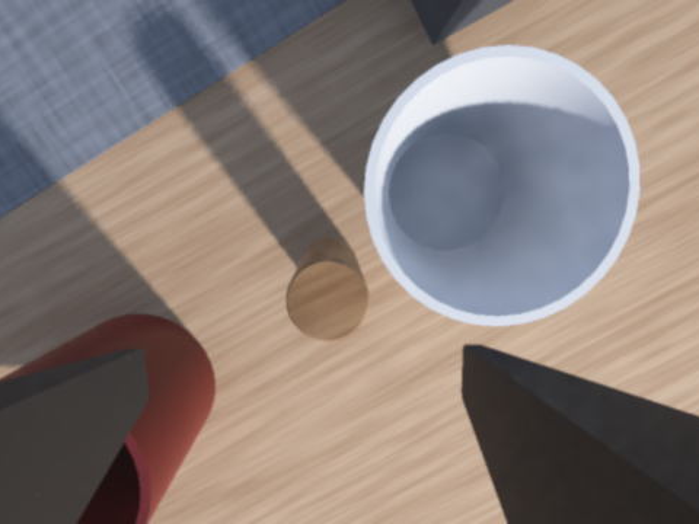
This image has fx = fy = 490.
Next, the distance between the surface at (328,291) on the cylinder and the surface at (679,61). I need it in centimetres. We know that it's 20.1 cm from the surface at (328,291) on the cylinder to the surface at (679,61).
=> 20.1 cm
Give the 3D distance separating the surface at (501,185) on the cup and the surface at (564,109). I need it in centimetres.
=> 6.4 cm
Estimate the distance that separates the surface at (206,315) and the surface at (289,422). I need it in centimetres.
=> 6.8 cm
